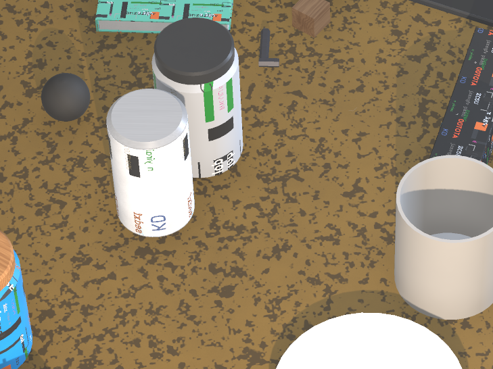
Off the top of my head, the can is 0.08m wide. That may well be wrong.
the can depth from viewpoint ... 1.86m
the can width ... 0.06m
